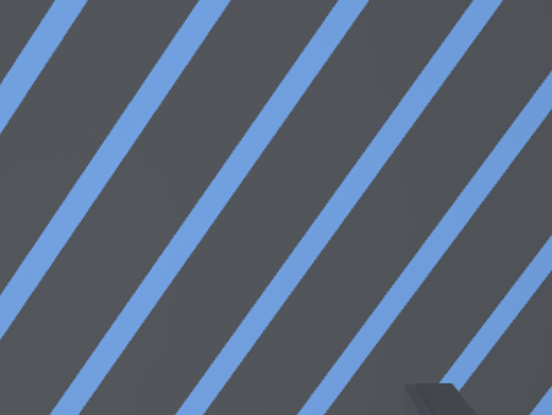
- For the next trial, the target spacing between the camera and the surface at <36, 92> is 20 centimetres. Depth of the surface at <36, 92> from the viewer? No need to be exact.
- approximately 18 centimetres
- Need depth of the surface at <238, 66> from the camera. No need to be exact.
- approximately 19 centimetres
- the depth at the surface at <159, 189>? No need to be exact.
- approximately 20 centimetres
